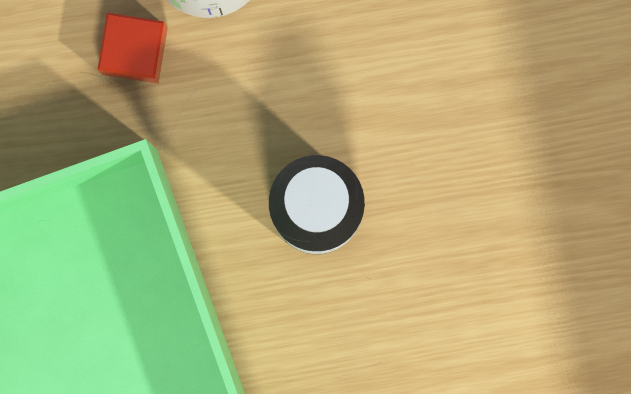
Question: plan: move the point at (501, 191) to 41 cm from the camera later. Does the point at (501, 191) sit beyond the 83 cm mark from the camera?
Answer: yes

